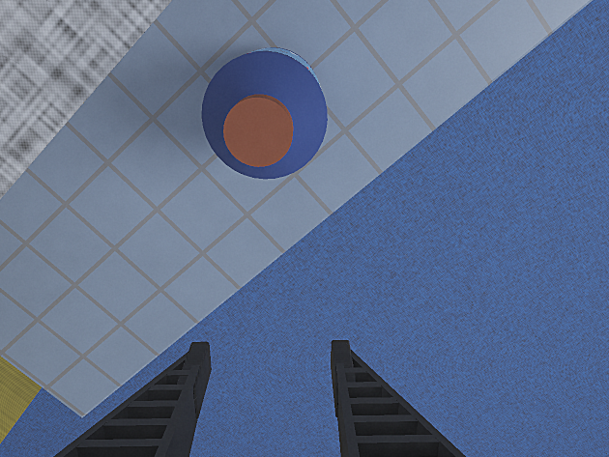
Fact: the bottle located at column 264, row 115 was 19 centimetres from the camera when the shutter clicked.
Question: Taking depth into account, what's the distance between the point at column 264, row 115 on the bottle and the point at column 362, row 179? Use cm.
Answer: 14.5 cm

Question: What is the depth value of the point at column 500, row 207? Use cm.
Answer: 113.8 cm

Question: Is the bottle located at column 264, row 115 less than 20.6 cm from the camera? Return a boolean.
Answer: true

